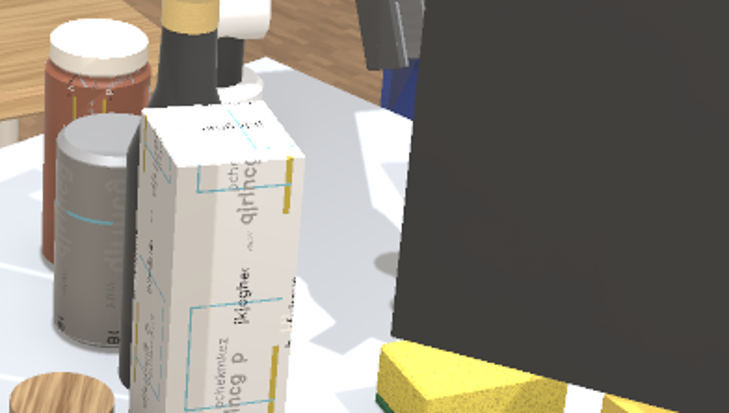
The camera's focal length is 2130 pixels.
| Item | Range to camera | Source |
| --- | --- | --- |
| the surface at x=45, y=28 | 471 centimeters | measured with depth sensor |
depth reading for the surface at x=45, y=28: 471 centimeters
